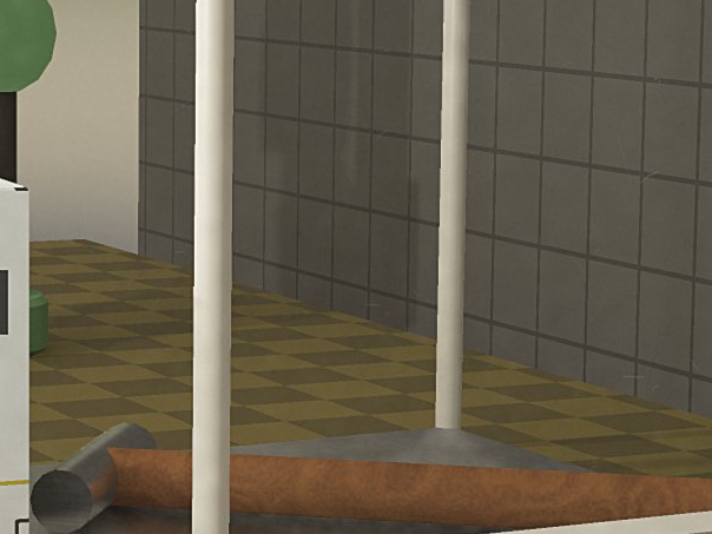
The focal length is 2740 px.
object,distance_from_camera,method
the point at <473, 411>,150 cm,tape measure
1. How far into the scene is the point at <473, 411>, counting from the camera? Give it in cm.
Depth: 150 cm.
